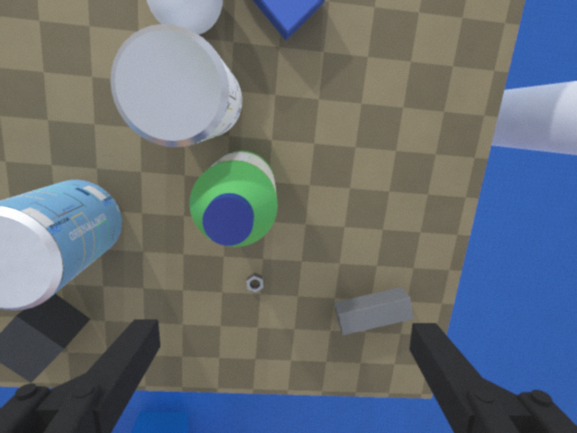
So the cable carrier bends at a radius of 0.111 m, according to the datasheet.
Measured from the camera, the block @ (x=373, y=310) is 0.353 m away.
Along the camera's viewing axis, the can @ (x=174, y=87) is 0.196 m out.
